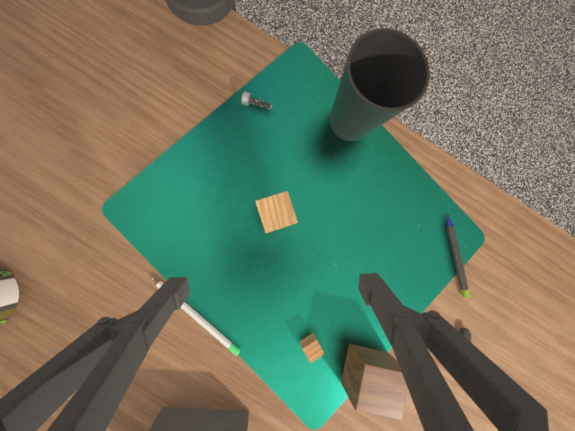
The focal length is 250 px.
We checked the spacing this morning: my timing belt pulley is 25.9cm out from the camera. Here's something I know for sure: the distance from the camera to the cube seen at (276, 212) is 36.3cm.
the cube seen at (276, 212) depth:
36.3cm
